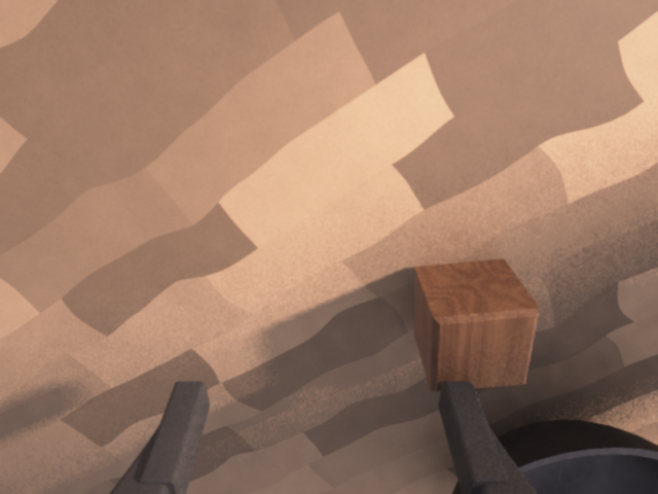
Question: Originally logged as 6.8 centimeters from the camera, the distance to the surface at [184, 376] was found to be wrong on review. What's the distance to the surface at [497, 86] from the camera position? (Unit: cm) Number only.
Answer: 10.3

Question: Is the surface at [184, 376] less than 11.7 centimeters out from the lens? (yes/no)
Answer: no

